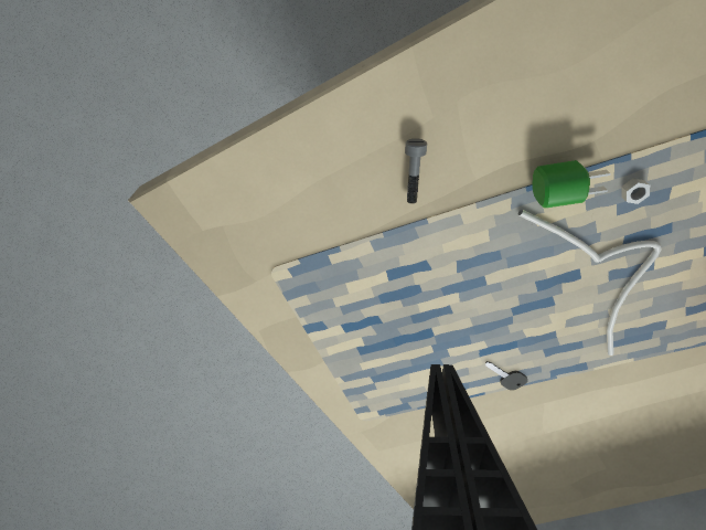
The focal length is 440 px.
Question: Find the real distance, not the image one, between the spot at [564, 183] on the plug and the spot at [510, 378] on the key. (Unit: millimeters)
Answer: 235 millimeters

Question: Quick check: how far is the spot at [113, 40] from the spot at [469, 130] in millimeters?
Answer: 1146 millimeters

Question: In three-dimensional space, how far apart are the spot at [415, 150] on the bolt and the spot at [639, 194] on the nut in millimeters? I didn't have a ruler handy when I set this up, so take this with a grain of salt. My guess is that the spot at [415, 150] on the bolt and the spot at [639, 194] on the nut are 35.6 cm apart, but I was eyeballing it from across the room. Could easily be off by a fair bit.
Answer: 178 millimeters

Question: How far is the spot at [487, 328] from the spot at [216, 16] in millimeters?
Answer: 1037 millimeters

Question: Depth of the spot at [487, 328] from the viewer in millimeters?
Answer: 421 millimeters

